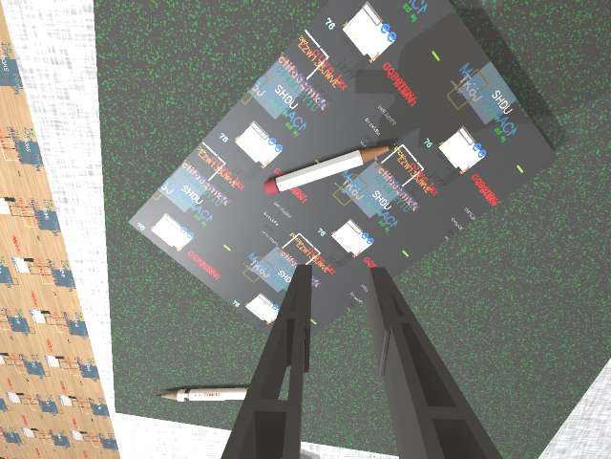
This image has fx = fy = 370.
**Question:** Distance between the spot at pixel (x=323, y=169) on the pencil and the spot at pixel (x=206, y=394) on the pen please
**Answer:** about 24.1 cm

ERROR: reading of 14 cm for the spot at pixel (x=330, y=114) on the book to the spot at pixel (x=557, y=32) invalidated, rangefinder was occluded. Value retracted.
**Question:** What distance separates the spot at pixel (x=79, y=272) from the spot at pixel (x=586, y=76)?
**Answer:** about 38.3 cm

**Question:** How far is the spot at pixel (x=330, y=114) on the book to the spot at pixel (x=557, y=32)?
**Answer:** about 13.8 cm

